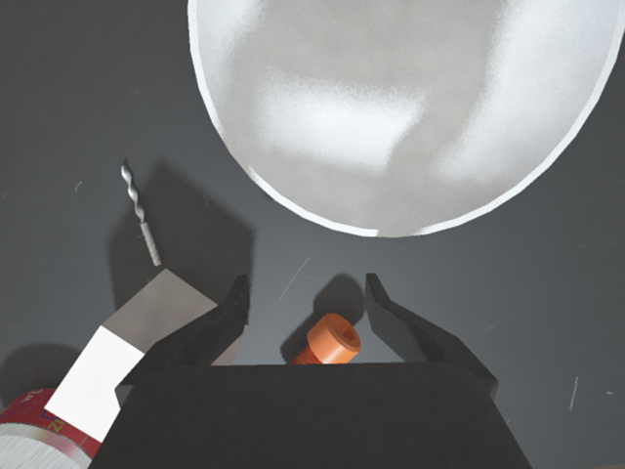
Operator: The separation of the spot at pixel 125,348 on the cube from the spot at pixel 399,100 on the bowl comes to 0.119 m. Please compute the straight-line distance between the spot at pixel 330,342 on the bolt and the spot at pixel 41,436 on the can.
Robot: 0.129 m
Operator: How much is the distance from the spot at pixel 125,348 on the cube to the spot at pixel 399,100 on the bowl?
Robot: 0.119 m
